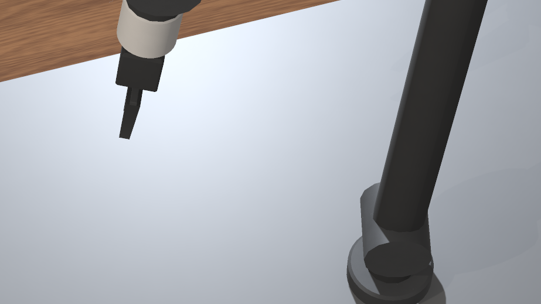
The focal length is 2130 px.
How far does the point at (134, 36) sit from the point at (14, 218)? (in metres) 0.6
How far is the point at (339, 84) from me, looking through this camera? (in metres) 3.08
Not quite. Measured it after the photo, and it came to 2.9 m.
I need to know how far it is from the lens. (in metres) 2.9
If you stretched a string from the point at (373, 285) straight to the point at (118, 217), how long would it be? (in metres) 0.35
